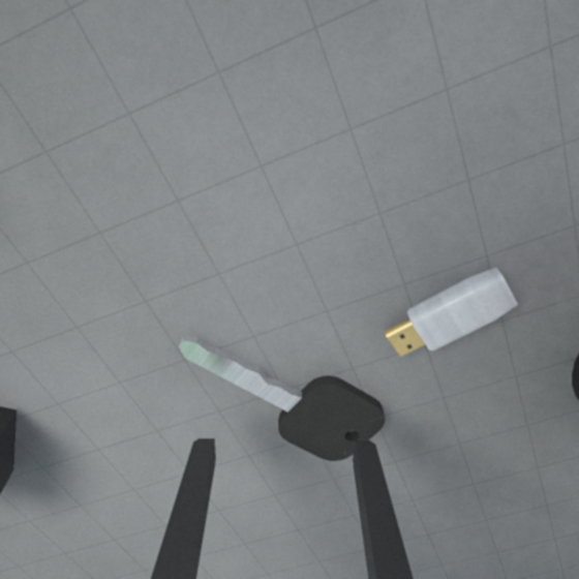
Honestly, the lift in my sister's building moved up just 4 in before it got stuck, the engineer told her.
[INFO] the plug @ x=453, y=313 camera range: 4 in.
